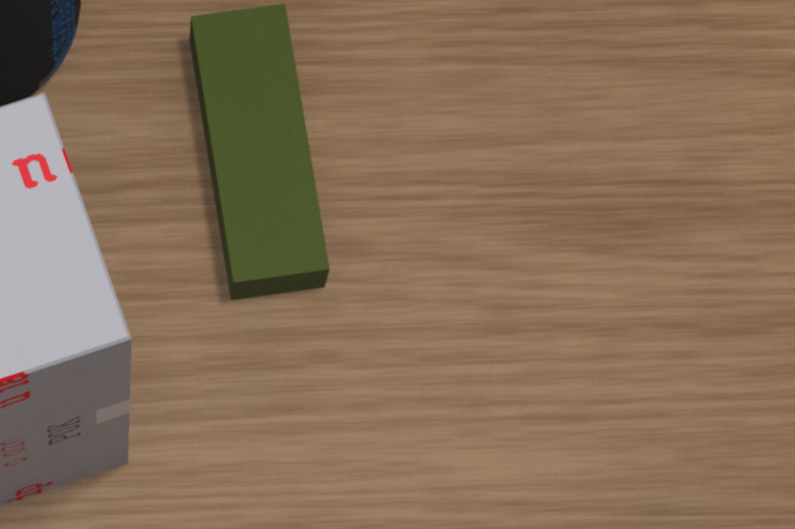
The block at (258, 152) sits 88cm from the camera.
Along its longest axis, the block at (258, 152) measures 9cm.
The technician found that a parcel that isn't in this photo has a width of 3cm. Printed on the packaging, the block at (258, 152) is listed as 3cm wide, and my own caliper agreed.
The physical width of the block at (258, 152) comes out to 3cm.
